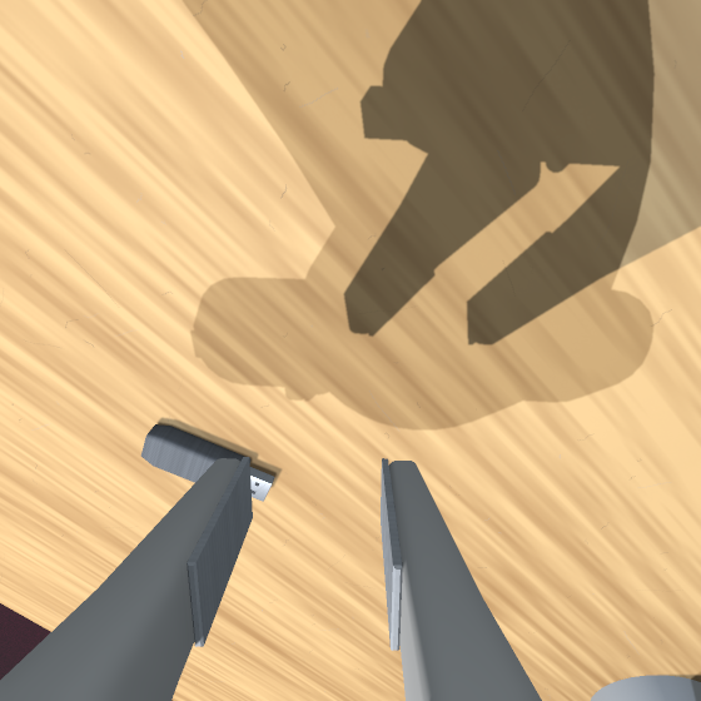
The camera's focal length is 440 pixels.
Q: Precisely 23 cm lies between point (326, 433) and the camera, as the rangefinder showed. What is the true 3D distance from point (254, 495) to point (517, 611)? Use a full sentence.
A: The 3D distance between point (254, 495) and point (517, 611) comes to 18.4 cm.
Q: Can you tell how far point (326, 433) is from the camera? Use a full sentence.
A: Point (326, 433) is at a depth of 23 cm.
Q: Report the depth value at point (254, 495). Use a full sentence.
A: Seen from the camera, point (254, 495) lies at a depth of 24.5 cm.
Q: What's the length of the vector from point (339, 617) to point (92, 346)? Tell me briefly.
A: Straight-line distance, point (339, 617) to point (92, 346): 24 cm.
